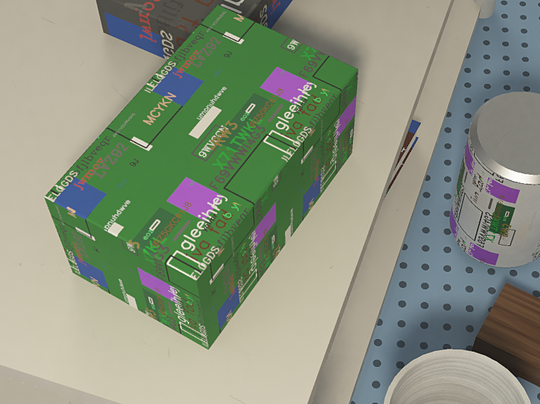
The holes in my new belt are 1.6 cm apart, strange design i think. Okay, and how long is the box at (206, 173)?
13.9 cm
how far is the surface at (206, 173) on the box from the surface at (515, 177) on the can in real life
26.9 cm
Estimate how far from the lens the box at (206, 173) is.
41.6 cm
